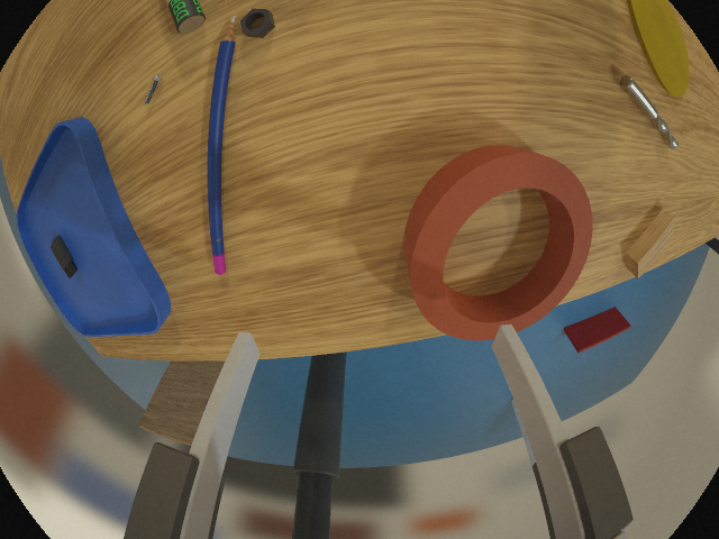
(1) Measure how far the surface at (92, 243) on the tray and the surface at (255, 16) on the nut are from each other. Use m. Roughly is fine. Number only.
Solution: 0.2
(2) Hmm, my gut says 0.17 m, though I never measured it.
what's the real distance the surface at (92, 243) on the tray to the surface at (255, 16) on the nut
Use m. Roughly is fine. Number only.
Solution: 0.2
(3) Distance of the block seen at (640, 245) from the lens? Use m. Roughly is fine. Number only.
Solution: 0.11
